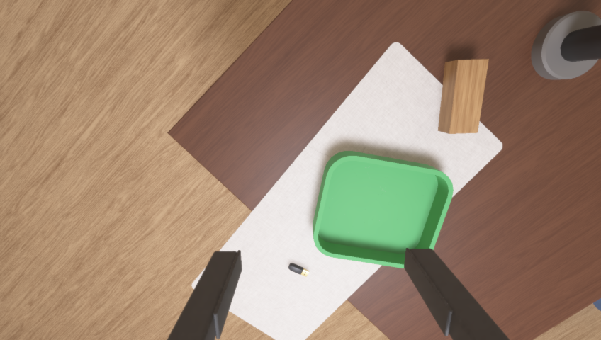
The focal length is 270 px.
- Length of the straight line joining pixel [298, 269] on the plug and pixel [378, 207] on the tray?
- 183 millimeters.
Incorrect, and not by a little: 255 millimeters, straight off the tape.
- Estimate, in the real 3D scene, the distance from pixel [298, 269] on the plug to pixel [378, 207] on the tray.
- 255 millimeters.
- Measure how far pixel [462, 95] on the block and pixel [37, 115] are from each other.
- 2065 millimeters.
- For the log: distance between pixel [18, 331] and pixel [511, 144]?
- 3091 millimeters.
